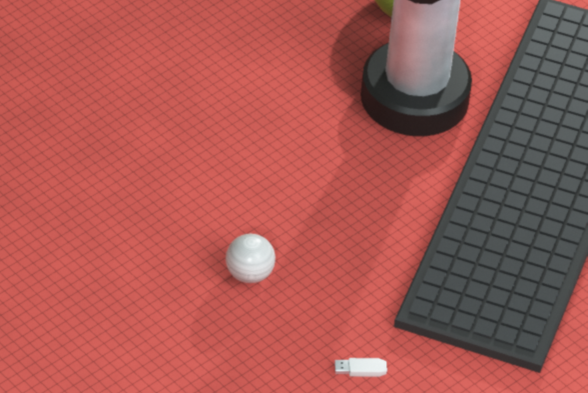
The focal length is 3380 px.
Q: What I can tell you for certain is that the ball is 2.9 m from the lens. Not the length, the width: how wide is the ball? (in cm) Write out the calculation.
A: Depth ≈ 290.0 cm (from the question)
Endpoints: (226, 258), (275, 258)
Size in the image = 275 - 226 = 49 px
Real size = depth * size in the image / focal length = 290.0 * 49 / 3380 = 4.2 cm
